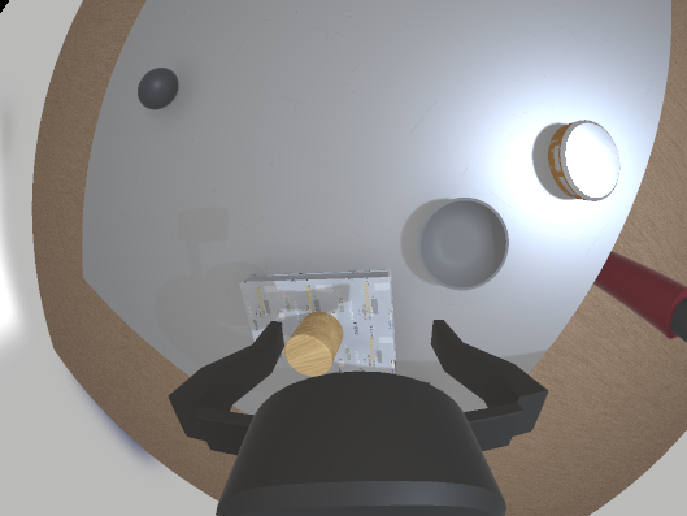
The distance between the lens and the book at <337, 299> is 0.291 m.
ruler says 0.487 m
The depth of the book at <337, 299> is 0.487 m.
